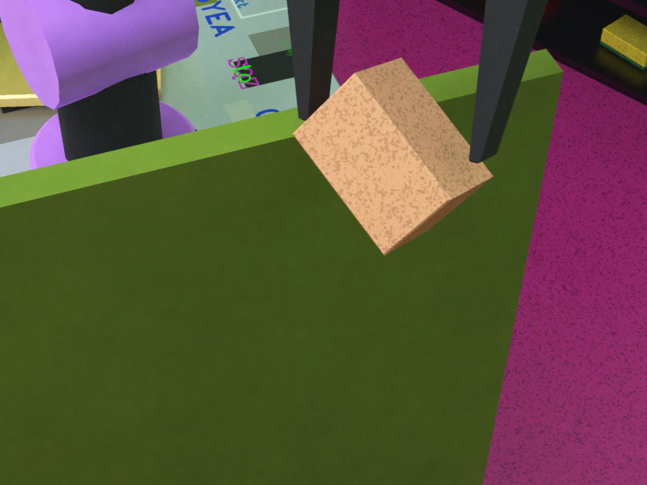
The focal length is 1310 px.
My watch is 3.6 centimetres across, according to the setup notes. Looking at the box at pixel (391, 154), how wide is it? About 5.8 centimetres
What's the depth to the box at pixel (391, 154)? About 54.3 centimetres
